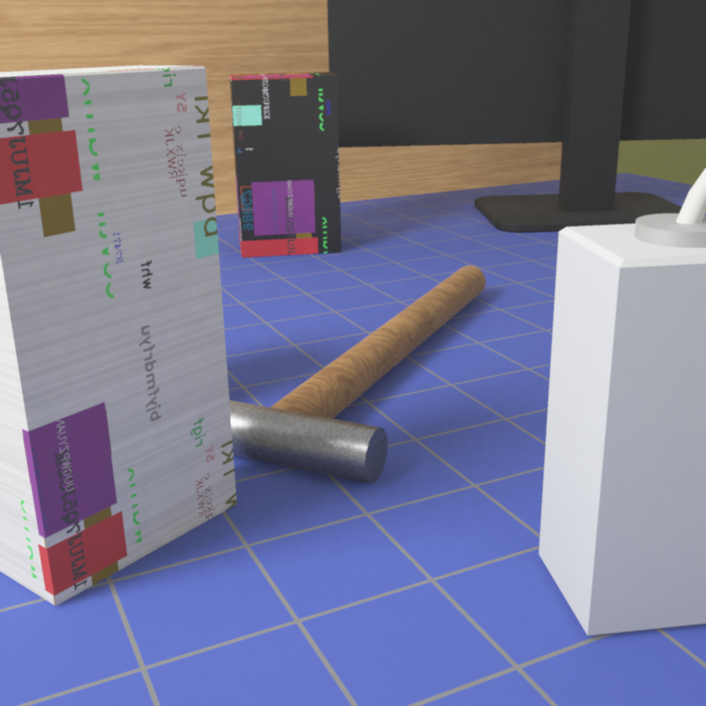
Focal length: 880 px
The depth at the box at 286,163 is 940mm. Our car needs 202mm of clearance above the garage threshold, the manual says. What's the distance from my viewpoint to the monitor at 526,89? 1094mm
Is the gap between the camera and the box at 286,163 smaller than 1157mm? yes
